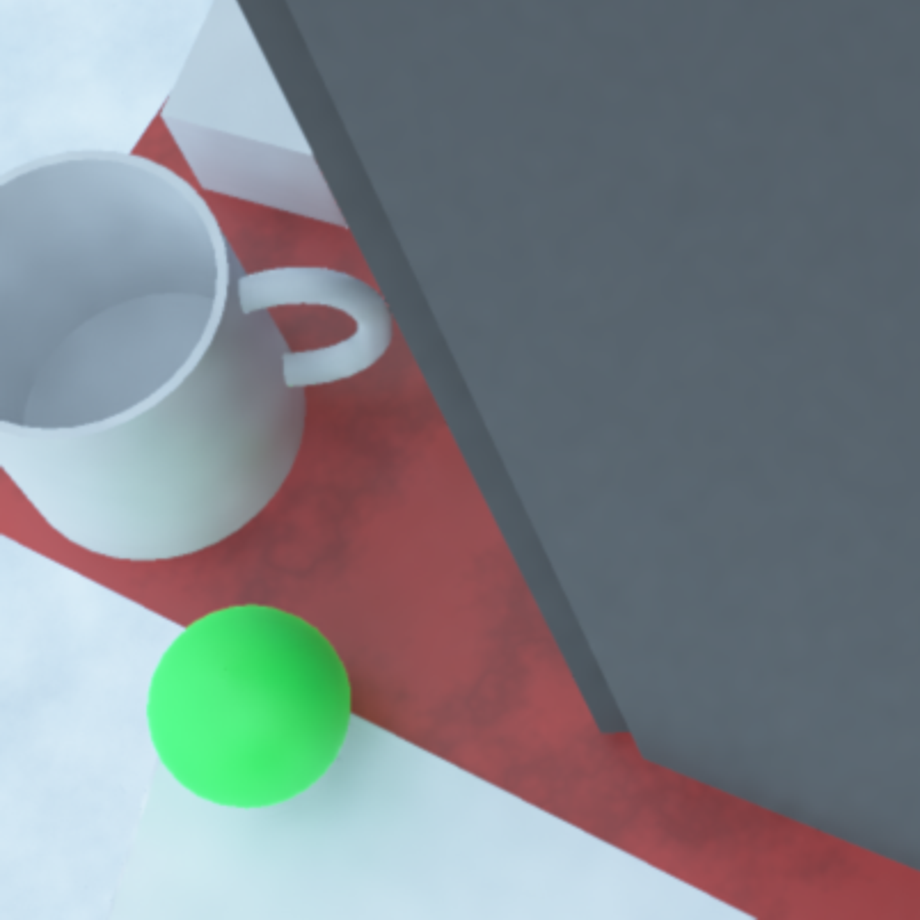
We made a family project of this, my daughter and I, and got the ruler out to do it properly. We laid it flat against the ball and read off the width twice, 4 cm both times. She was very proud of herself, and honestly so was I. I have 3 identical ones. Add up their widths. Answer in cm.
That would be 12 centimetres.
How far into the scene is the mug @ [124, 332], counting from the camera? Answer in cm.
The distance between the lens and the mug @ [124, 332] is 76.1 centimetres.
